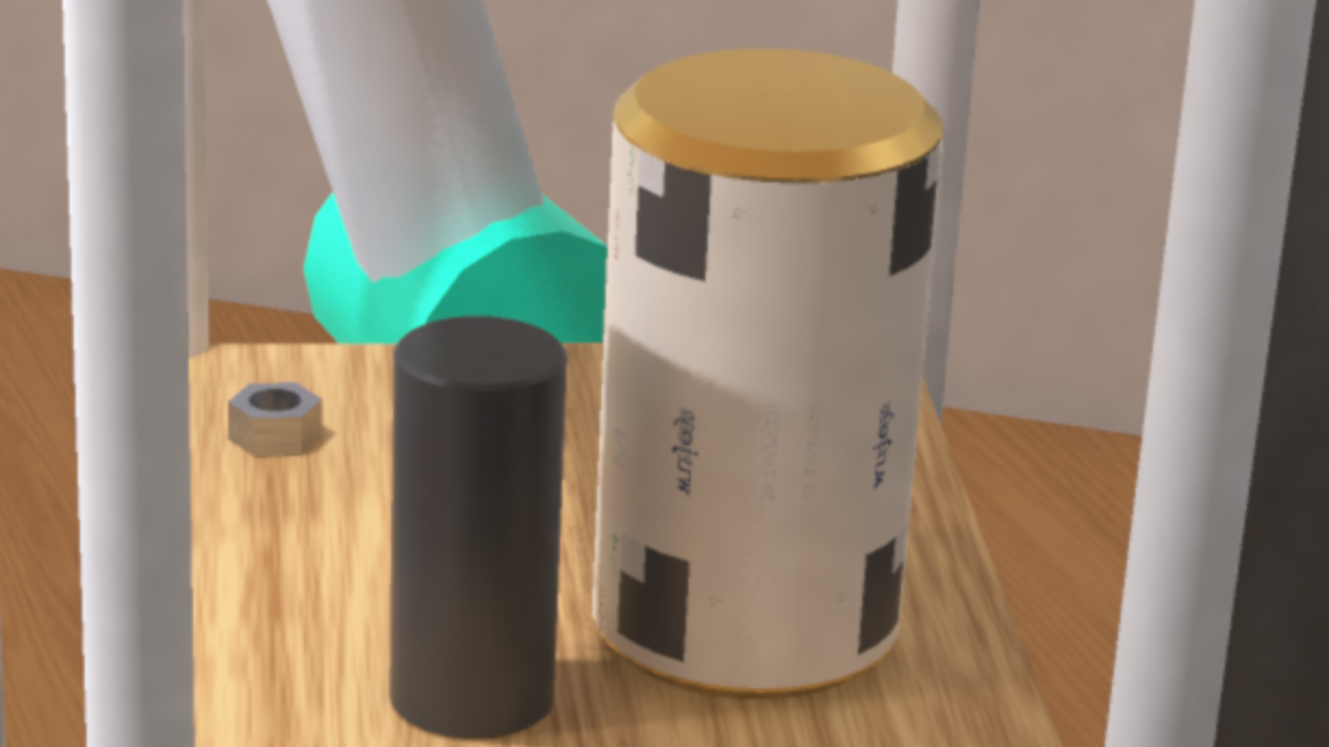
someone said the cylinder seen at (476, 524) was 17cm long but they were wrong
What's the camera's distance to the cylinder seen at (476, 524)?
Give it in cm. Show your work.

Actual span ≈ 8.5 cm
Edges: (472, 737), (481, 318)
Apparent span = sqrt((481 - 472)^2 + (737 - 318)^2) = 419 px
Focal length ≈ 3750 px
Depth = focal length * actual span / apparent span = 3750 * 8.5 / 419 = 76.1 cm
